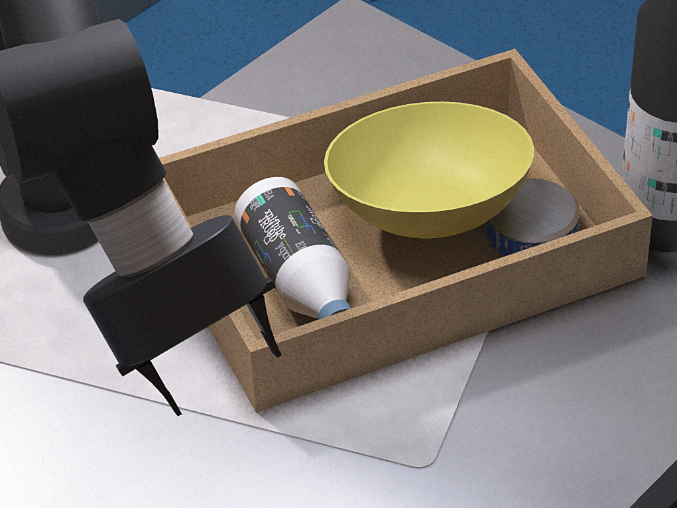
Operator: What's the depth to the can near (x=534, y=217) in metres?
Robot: Approximately 1.8 m.
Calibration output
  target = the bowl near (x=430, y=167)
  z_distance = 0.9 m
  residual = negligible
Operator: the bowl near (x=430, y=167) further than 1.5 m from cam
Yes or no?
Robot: No.
